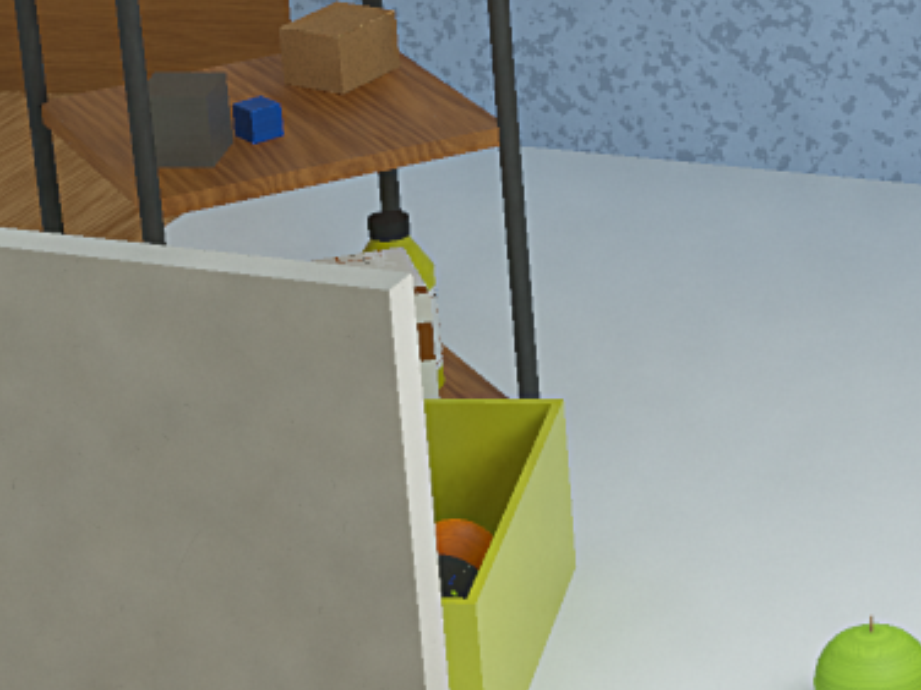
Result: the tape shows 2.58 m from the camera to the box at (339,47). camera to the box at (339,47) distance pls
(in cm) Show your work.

Depth ≈ 258.0 cm (from the question)
So the depth is 258.0 cm.
